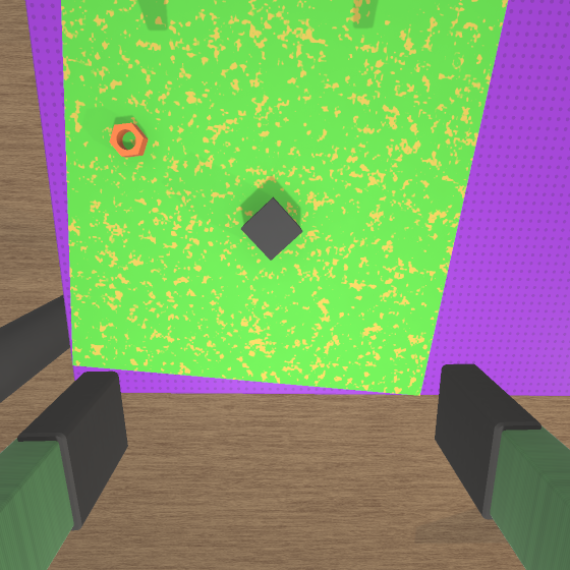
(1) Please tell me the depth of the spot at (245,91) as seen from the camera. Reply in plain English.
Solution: The spot at (245,91) has a depth from the camera of 13.1 in.
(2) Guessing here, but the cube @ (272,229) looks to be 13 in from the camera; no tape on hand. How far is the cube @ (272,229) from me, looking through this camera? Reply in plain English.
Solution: The depth of the cube @ (272,229) is 12.9 in.
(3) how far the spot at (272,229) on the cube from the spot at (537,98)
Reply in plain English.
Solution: The straight-line distance between the spot at (272,229) on the cube and the spot at (537,98) is 10.5 in.
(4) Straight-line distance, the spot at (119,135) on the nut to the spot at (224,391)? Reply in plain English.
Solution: The spot at (119,135) on the nut and the spot at (224,391) are 10.5 in apart.
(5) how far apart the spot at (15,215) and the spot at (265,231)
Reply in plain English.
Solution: Measured point to point, the spot at (15,215) and the spot at (265,231) are 46.4 in apart.
